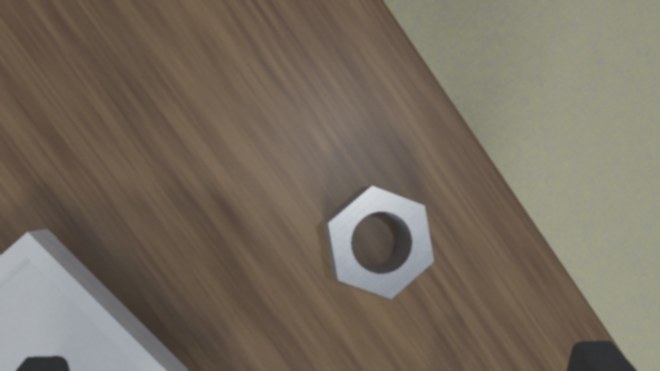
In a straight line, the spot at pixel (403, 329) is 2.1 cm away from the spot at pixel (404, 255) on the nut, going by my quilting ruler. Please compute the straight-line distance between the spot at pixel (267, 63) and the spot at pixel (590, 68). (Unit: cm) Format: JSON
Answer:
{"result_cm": 78}
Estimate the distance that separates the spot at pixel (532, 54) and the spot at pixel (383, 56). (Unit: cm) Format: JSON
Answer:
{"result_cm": 71.1}
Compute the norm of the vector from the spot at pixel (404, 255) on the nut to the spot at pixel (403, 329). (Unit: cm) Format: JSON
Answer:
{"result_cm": 2.1}
